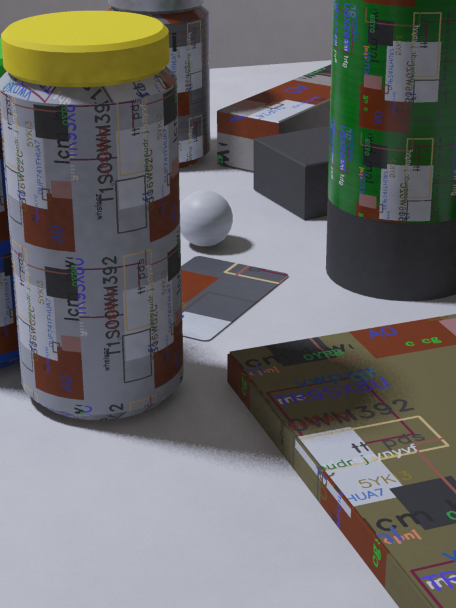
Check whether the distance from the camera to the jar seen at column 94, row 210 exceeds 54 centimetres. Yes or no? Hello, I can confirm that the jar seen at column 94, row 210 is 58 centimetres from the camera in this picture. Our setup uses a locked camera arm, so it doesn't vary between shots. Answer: yes
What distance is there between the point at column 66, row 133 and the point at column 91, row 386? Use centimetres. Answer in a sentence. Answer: Going straight from the point at column 66, row 133 to the point at column 91, row 386 covers 12 centimetres.
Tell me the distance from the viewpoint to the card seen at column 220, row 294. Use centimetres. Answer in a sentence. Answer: The card seen at column 220, row 294 has a depth from the camera of 77 centimetres.
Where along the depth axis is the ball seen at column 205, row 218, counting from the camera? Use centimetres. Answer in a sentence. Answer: The ball seen at column 205, row 218 sits 81 centimetres from the camera.
